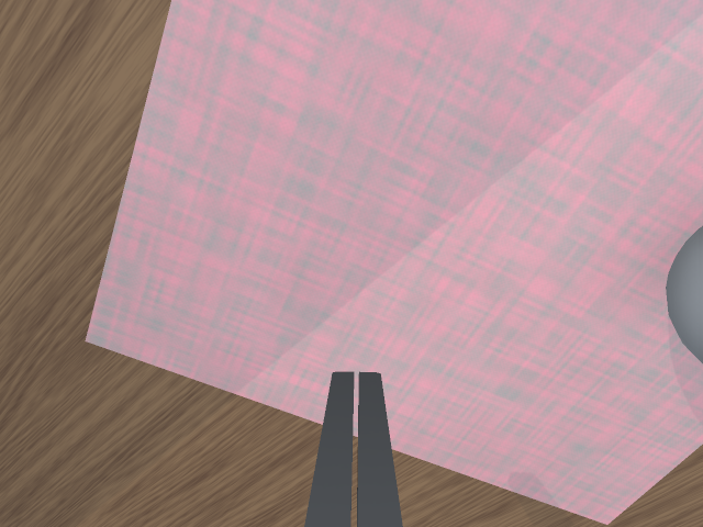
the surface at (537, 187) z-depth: 6 inches
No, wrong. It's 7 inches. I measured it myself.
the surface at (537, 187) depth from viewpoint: 7 inches
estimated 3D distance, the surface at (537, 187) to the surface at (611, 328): 3 inches
